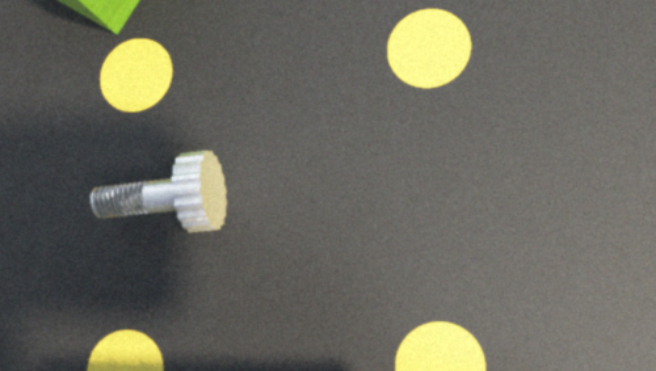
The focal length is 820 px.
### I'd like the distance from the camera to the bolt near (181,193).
~14.2 cm

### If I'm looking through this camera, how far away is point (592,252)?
~13.9 cm

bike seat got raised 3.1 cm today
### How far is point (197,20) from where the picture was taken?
~16.5 cm

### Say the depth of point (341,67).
~15.6 cm

